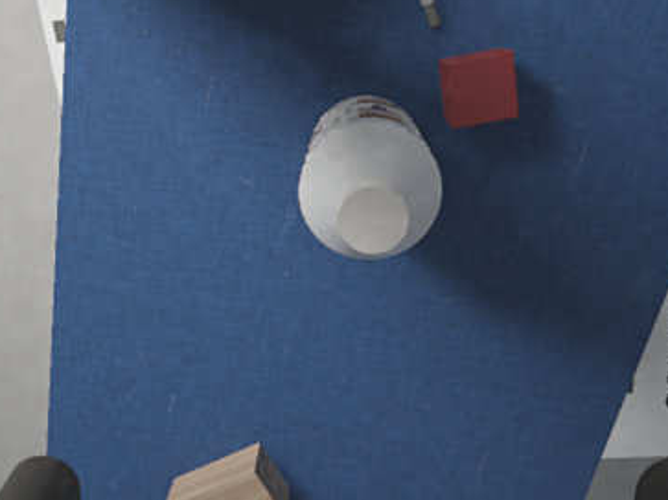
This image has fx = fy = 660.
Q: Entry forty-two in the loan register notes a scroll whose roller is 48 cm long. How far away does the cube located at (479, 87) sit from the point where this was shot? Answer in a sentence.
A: The camera depth at the cube located at (479, 87) is 37.7 cm.
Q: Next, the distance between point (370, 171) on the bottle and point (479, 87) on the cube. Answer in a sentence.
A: The direct distance between point (370, 171) on the bottle and point (479, 87) on the cube works out to 11.5 cm.
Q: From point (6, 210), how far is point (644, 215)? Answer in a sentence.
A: The direct distance between point (6, 210) and point (644, 215) works out to 106 cm.
